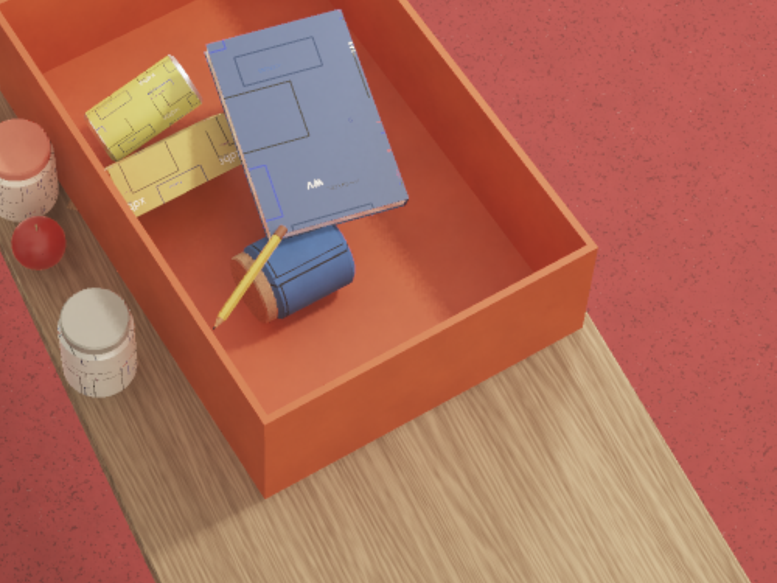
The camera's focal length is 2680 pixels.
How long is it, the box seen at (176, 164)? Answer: 0.14 m
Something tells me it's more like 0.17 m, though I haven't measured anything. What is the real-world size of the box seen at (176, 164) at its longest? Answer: 0.14 m
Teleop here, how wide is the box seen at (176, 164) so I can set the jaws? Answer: 0.06 m
